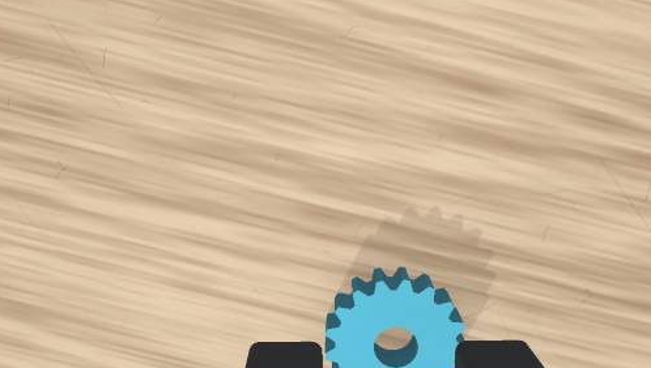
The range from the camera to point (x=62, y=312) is 212 mm.
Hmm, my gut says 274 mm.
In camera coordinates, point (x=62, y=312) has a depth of 212 mm.
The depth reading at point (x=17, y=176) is 204 mm.
